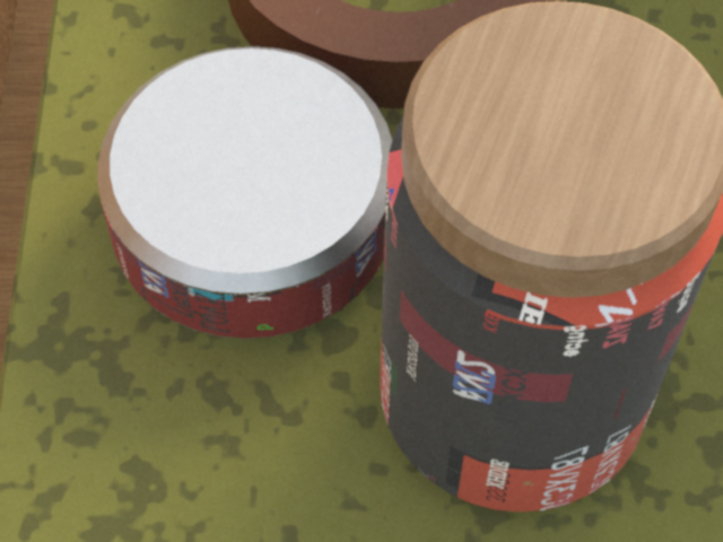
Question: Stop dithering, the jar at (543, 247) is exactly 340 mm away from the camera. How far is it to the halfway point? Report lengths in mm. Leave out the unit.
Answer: 170

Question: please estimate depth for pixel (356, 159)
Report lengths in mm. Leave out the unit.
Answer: 485

